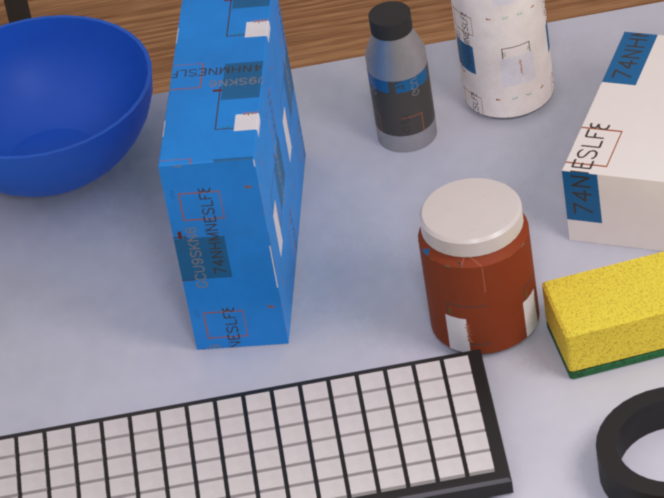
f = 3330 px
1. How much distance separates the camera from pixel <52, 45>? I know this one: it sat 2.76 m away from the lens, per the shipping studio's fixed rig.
2.76 m.
